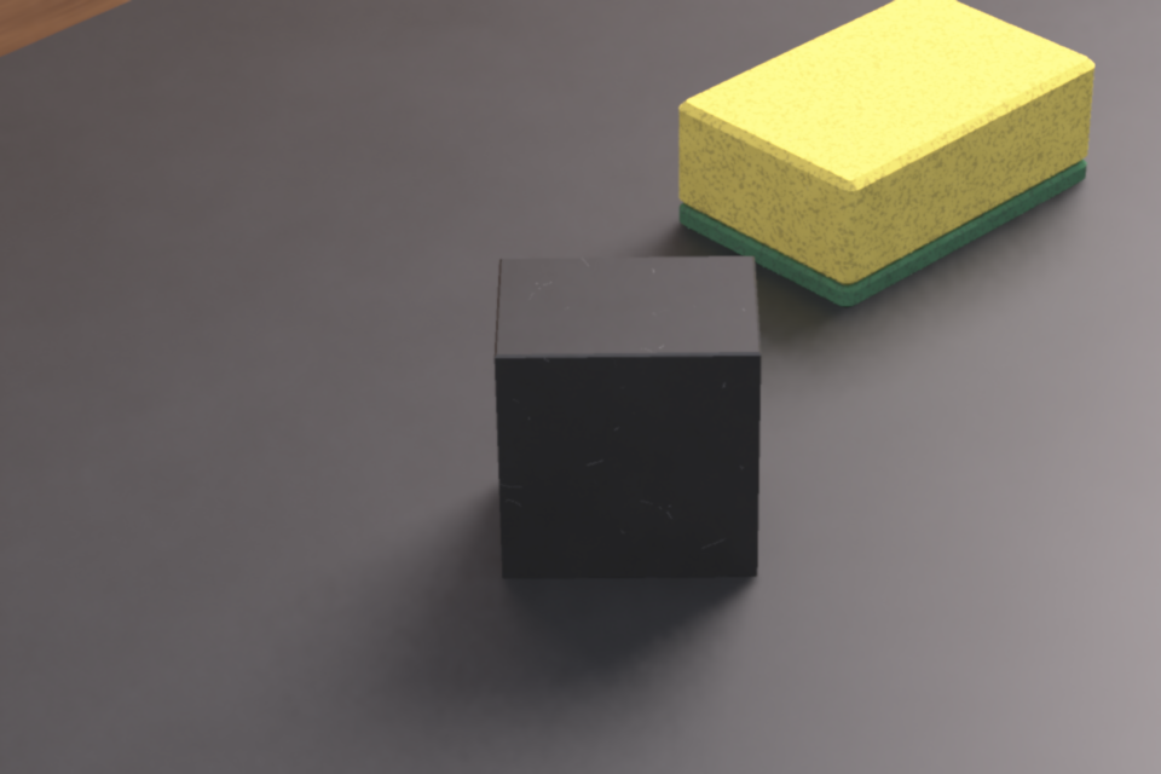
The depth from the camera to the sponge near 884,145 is 840 millimeters.
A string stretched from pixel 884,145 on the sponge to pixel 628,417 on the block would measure 149 millimeters.
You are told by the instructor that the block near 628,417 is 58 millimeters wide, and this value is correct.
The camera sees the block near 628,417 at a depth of 725 millimeters.
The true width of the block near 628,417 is 58 millimeters.
